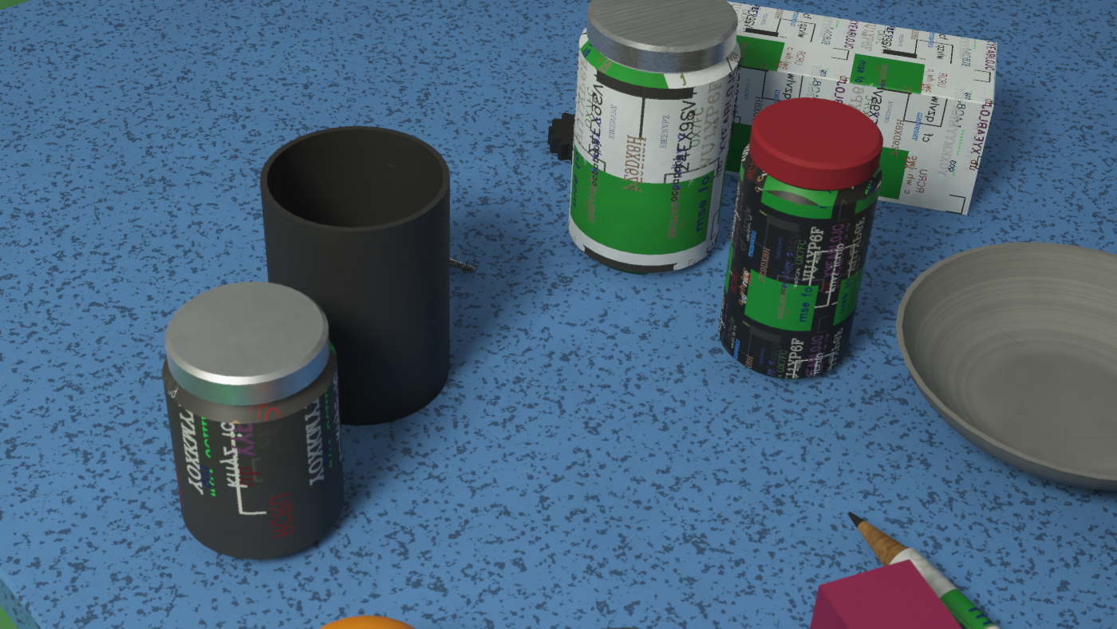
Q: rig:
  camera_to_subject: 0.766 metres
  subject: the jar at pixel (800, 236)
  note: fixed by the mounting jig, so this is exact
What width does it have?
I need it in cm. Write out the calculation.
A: Distance from the camera = 76.6 cm (given)
Endpoints: (732, 228), (867, 248)
Size in the image = √((867 - 732)² + (248 - 228)²) = 136 px
Focal length ≈ 1630 px
Real size = distance from the camera × size in the image / focal length = 76.6 × 136 / 1630 = 6.4 cm
